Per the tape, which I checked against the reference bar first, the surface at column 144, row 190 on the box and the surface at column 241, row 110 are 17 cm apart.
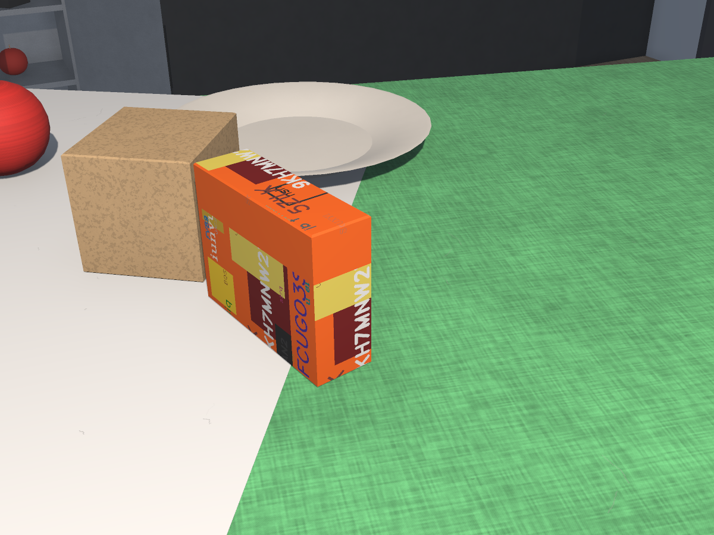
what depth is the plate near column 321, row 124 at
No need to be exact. 44 cm
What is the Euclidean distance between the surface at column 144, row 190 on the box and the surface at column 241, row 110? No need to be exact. 17 cm
